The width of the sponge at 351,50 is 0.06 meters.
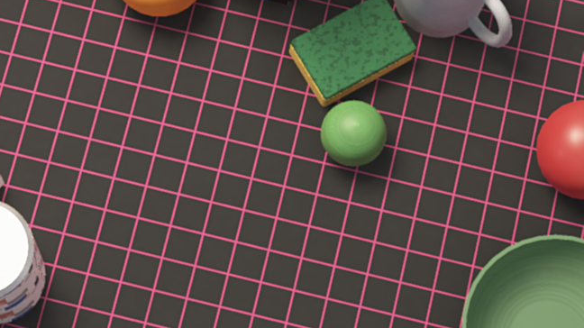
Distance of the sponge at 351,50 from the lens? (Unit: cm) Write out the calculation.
Actual size ≈ 6.0 cm (from the question)
Edges: (335, 17), (370, 81)
Size in pixels = √((370 − 335)² + (81 − 17)²) = 73 px
Focal length ≈ 1530 px
Depth = focal length × actual size ÷ size in pixels = 1530 × 6.0 ÷ 73 = 125.8 cm
